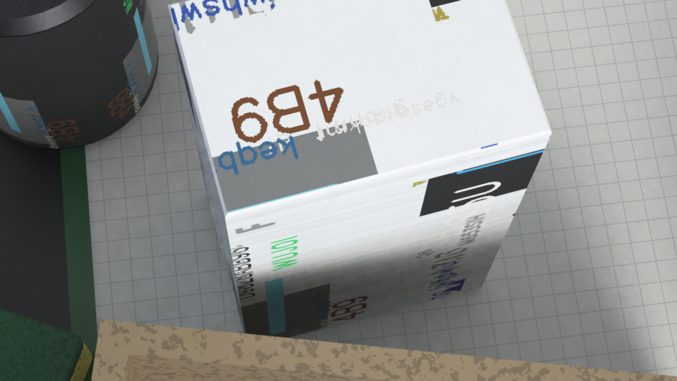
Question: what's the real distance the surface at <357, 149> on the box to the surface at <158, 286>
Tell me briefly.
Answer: Roughly 17.6 cm.

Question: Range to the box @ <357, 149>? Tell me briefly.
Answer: 38.1 cm, roughly.

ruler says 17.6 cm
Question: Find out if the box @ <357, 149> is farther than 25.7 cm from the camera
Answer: Nope

